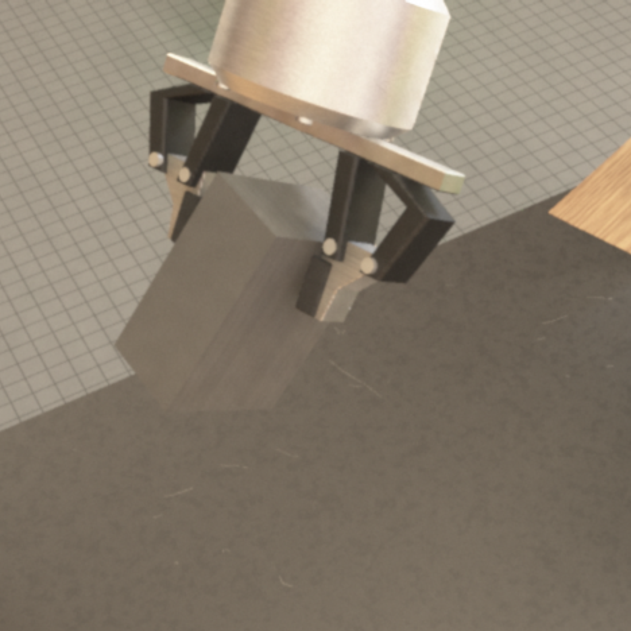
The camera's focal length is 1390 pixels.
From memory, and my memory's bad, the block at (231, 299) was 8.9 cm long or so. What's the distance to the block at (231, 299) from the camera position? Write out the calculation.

Physical span ≈ 8.0 cm
Opposite edges: (174, 411), (309, 187)
Span in pixels = √((309 − 174)² + (411 − 187)²) = 262 px
Depth = focal length × physical span / span in pixels = 1390 × 8.0 / 262 = 42.4 cm
